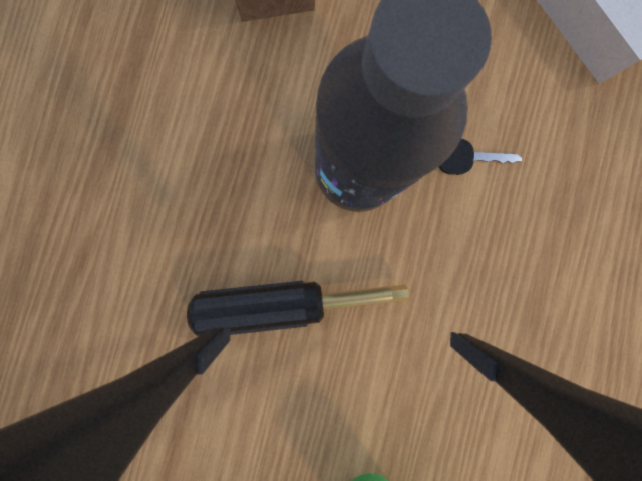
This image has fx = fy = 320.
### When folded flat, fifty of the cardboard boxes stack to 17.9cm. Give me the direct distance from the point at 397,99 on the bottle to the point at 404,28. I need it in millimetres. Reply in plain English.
Approximately 16 millimetres.

